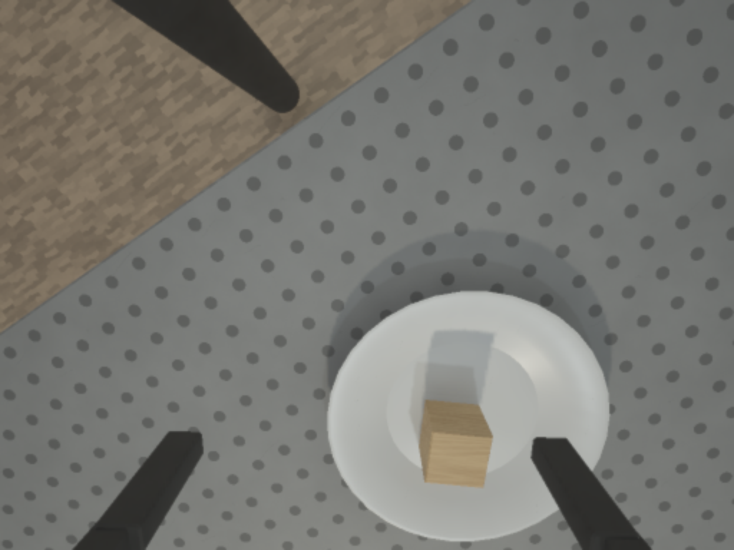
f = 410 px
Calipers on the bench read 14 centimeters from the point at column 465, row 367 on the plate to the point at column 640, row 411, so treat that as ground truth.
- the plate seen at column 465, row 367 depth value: 30 centimeters
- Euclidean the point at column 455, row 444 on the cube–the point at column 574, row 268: 15 centimeters
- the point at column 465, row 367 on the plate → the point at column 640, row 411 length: 14 centimeters
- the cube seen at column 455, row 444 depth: 27 centimeters
